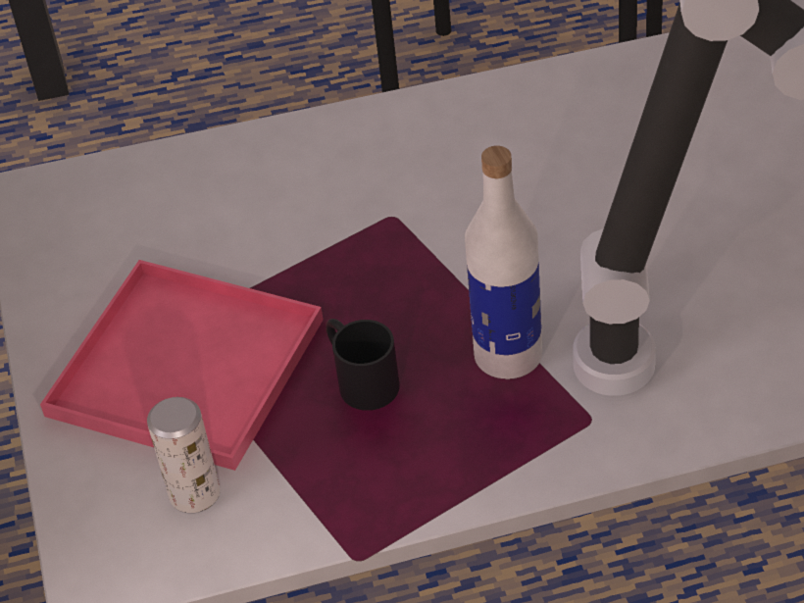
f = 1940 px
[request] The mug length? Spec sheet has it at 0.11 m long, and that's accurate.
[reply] 0.11 m
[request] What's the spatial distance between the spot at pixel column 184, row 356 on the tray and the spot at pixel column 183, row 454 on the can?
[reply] 0.27 m
